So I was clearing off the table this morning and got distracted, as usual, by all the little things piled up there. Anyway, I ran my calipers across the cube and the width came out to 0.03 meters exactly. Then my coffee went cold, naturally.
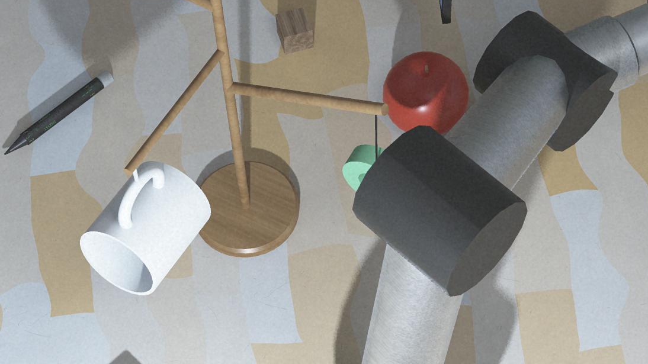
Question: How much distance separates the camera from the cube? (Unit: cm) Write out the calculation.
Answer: Actual size = 3.0 cm (from the question)
Endpoints: (278, 34), (310, 26)
Apparent size = √((310 − 278)² + (34 − 26)²) = 33 px
Focal length ≈ 1690 px
Depth = focal length × actual size / apparent size = 1690 × 3.0 / 33 = 153.6 cm
